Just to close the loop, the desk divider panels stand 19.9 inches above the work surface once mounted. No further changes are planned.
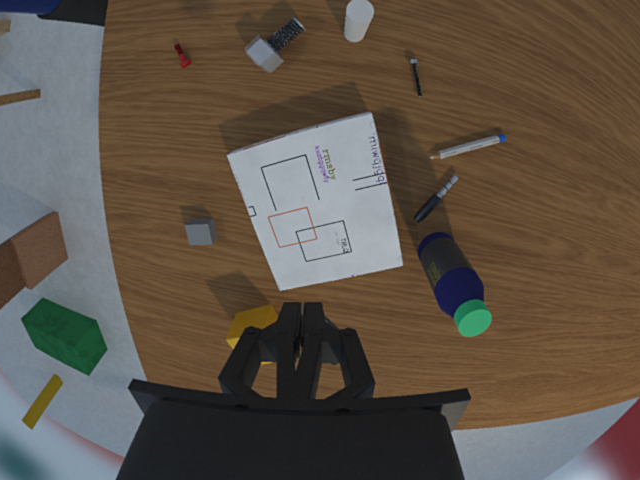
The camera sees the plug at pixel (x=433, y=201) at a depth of 11.7 inches.
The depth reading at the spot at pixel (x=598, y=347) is 16.1 inches.
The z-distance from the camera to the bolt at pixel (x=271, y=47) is 8.9 inches.
